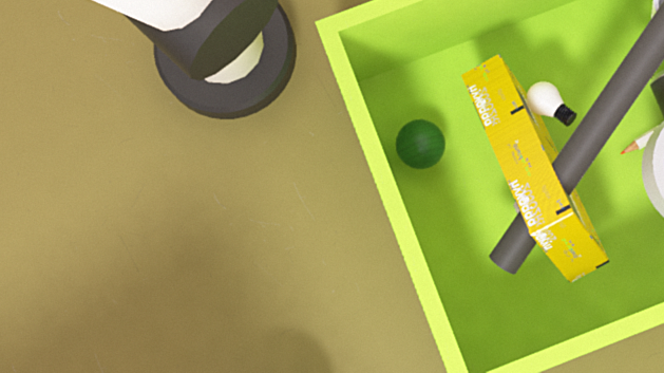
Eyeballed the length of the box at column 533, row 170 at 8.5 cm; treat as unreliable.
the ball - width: 4.1 cm
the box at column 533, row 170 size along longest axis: 18.8 cm
